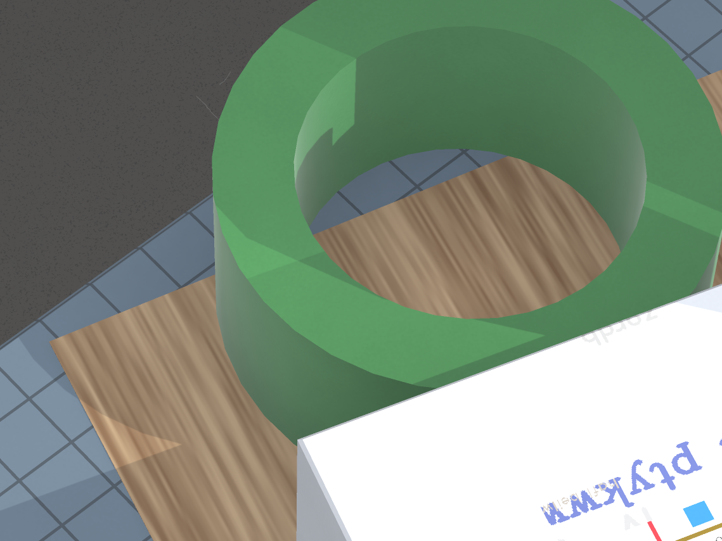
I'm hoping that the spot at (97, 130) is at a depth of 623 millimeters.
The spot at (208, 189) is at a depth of 1907 millimeters.
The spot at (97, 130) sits 1926 millimeters from the camera.
